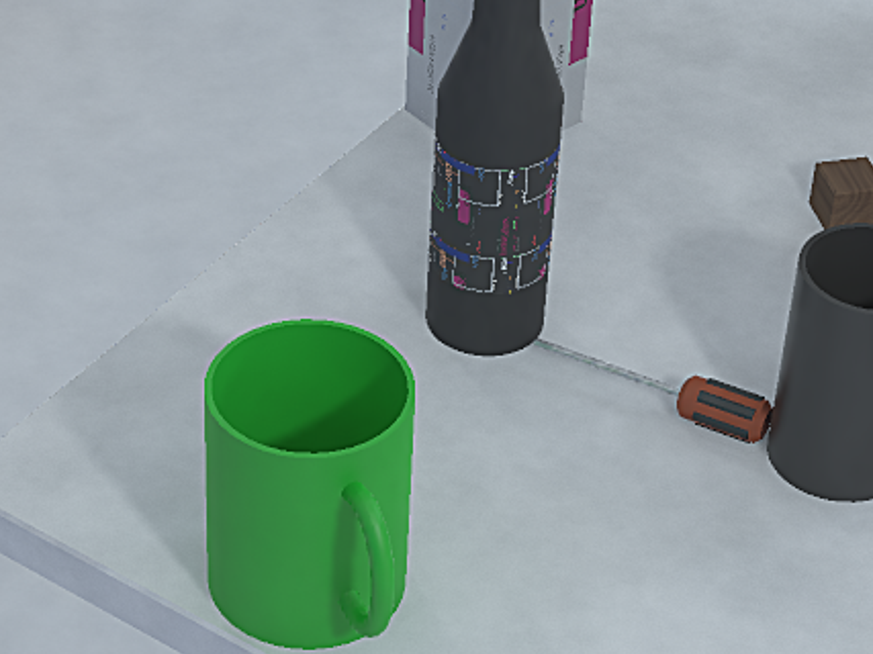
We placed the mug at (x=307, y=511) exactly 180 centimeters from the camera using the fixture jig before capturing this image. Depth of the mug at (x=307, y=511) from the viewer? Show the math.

Distance ≈ 180.0 cm (as stated)
So the depth is 180.0 cm.
